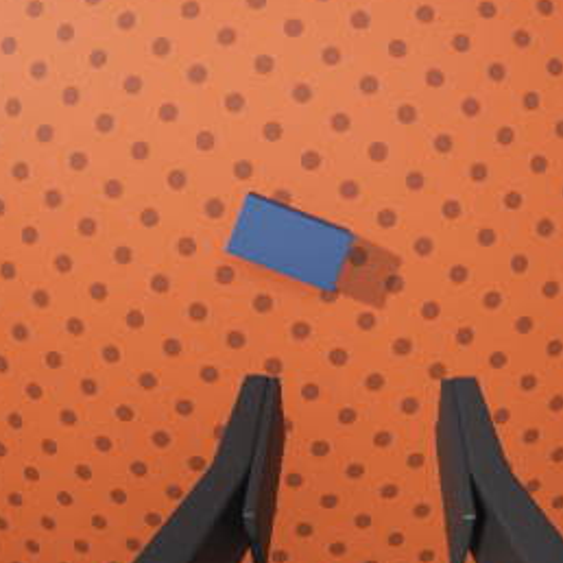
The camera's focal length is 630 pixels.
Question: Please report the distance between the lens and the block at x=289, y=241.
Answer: 0.38 meters

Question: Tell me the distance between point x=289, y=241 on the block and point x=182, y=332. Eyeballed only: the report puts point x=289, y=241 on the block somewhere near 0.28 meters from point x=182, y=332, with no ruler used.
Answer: 0.11 meters

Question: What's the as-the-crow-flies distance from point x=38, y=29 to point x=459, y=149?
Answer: 0.31 meters

